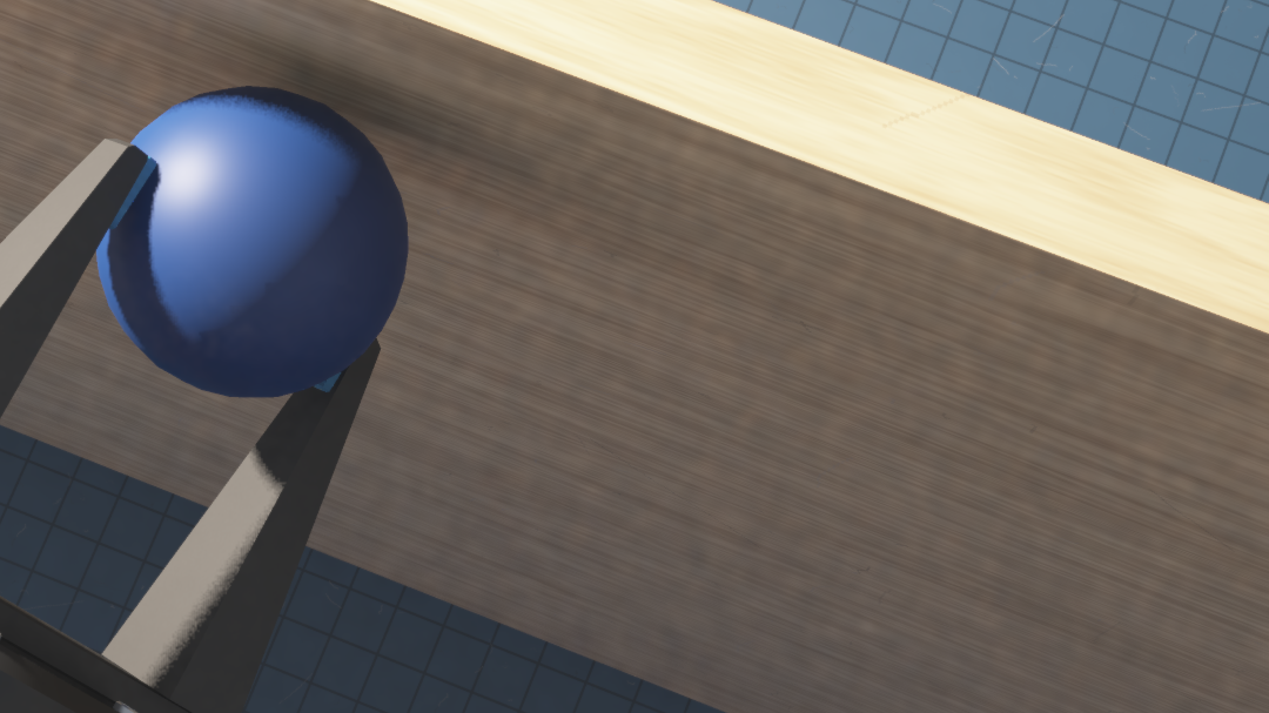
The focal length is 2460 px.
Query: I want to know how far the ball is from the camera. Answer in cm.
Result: 42 centimeters
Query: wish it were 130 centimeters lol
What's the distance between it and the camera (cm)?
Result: 42 centimeters
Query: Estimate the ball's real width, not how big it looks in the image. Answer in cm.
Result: 5 centimeters
